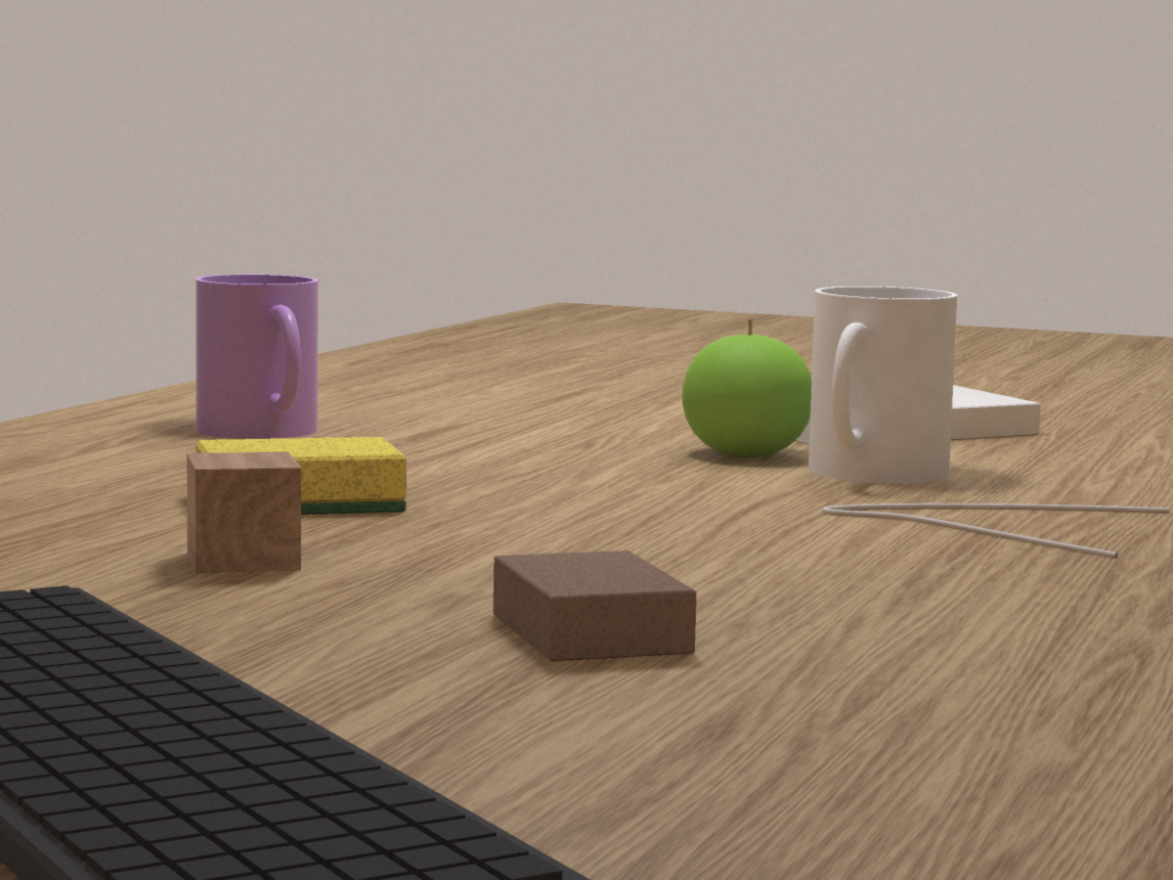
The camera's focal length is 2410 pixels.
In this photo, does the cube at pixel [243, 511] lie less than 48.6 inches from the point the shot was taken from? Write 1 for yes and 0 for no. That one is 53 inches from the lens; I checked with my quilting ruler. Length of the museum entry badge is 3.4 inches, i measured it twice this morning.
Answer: 0
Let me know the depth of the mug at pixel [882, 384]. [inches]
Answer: approx. 66.5 inches
